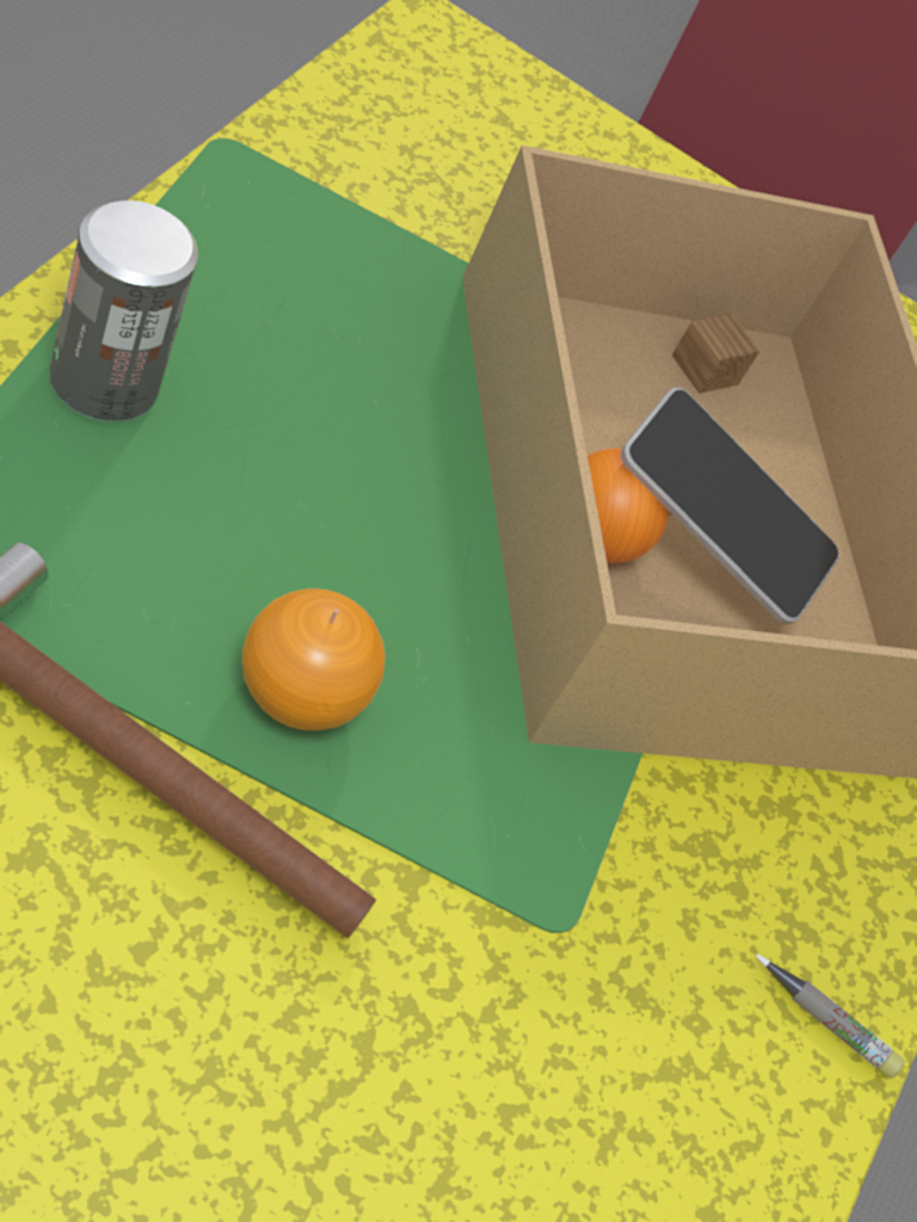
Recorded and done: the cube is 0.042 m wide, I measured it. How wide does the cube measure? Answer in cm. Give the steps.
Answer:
True size = 4.2 cm (as stated)
No estimate is needed, so the answer is 4.2 cm.
